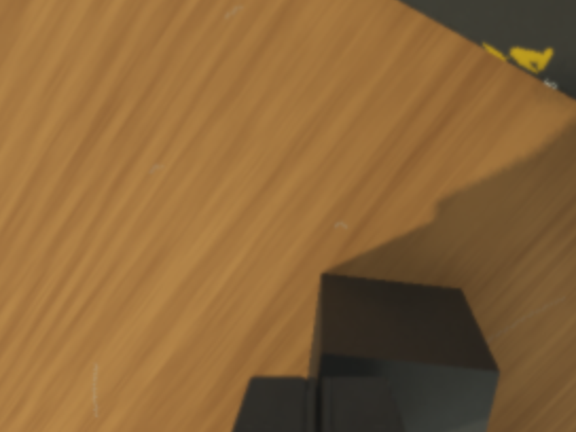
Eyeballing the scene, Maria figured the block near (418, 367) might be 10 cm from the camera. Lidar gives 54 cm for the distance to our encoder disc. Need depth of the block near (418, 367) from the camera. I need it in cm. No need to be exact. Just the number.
12
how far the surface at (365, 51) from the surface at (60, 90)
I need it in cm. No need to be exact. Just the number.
6
